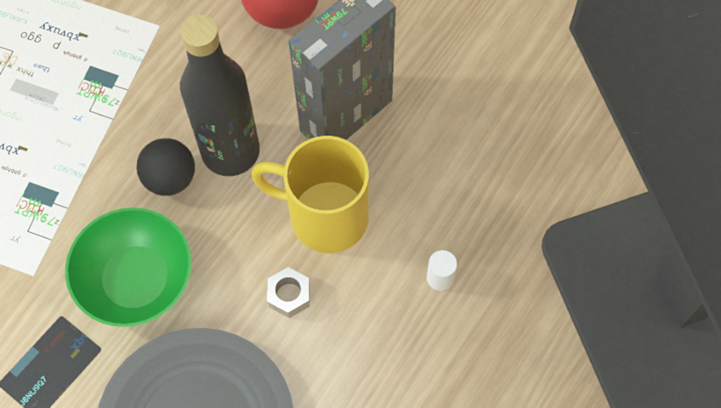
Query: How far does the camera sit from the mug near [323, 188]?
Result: Close to 1.148 m.
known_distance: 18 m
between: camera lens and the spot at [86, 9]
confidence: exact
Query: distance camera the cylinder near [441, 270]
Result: Depth: 1.075 m.
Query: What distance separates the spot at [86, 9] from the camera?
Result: That 18 m doesn't fit this picture. I'd estimate 1.234 m.
